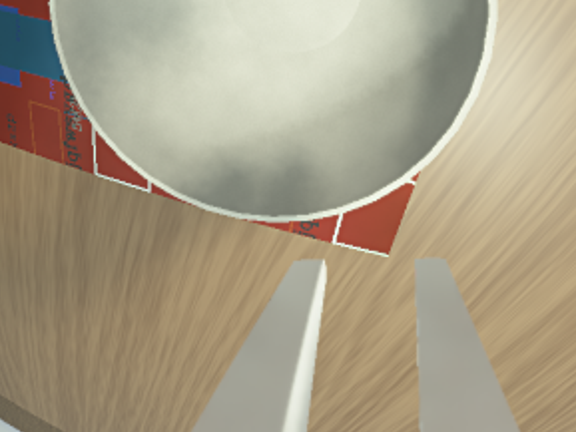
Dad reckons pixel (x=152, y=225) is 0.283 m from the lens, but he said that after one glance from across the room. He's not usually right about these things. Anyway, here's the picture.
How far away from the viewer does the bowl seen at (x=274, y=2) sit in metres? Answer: 0.228 m.
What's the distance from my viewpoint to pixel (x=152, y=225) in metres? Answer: 0.345 m.
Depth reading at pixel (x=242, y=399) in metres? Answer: 0.082 m.
